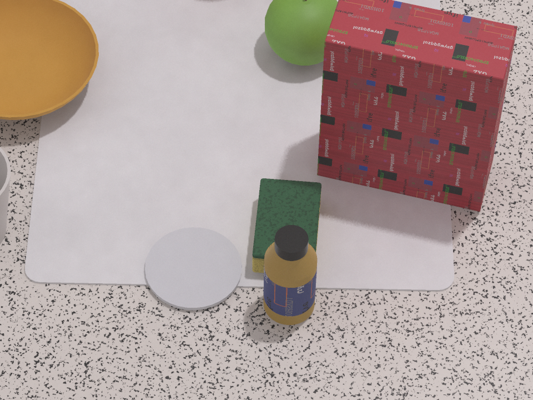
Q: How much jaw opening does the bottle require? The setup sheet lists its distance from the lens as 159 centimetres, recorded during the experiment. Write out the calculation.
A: Distance from the camera ≈ 159.0 cm, as given
Opposite edges: (264, 273), (316, 276)
Apparent size = √((316 - 264)² + (276 - 273)²) = 52 px
Focal length ≈ 1850 px
True size = distance from the camera · apparent size / focal length = 159.0 · 52 / 1850 = 4.5 cm
